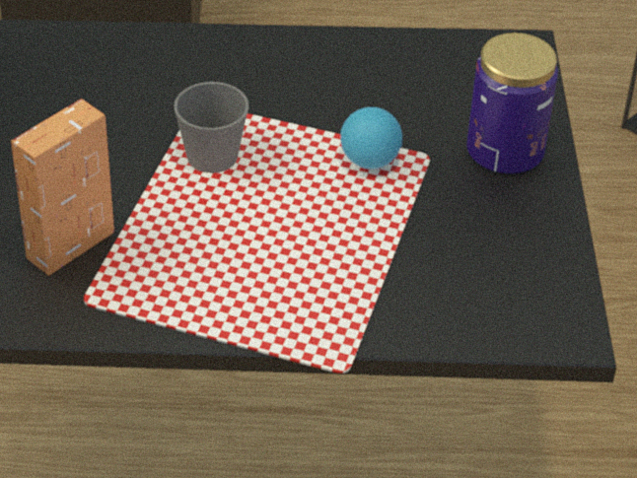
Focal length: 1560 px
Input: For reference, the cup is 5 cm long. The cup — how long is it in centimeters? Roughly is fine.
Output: 5 cm.
